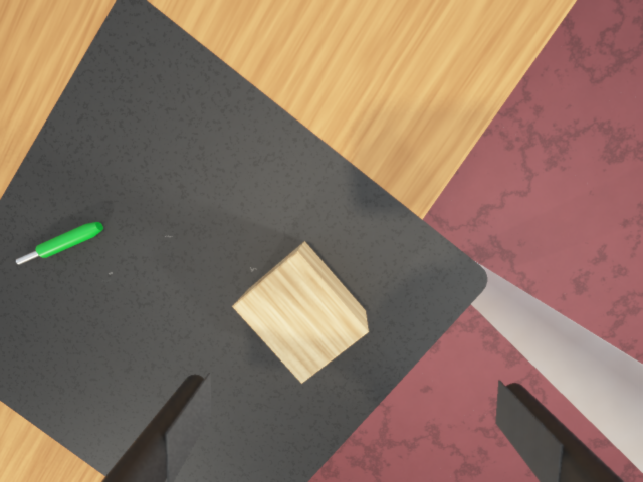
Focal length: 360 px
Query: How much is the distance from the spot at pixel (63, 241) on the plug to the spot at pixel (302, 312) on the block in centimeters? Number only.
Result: 14.9
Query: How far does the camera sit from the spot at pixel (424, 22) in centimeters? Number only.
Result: 18.7
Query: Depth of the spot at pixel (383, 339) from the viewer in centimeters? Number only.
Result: 21.6
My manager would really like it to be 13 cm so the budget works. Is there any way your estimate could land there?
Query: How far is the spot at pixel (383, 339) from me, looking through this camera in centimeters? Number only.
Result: 21.6
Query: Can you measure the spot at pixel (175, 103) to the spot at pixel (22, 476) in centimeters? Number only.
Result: 27.7
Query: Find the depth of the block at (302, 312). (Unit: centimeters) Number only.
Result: 18.3
